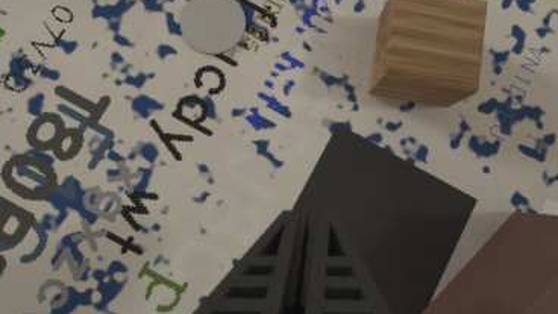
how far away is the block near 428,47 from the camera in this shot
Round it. Roughly 15 centimeters.
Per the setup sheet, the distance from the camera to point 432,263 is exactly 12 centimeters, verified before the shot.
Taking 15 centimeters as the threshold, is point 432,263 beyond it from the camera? No.
